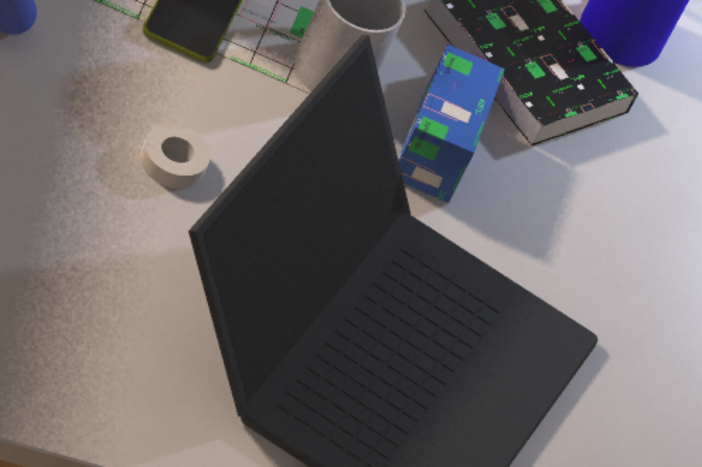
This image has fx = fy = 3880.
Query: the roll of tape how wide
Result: 6 centimeters, roughly.
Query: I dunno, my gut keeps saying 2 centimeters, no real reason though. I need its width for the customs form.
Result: I'd say 6 centimeters.
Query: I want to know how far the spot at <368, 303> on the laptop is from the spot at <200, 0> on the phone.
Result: I'd say 39 centimeters.
